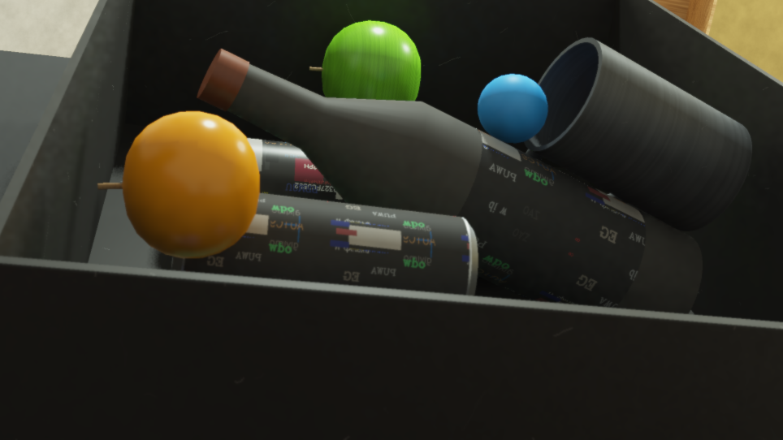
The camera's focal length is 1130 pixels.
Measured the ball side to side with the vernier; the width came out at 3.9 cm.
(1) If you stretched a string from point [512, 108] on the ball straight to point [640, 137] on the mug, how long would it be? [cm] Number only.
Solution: 7.1
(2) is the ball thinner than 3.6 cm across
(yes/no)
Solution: no
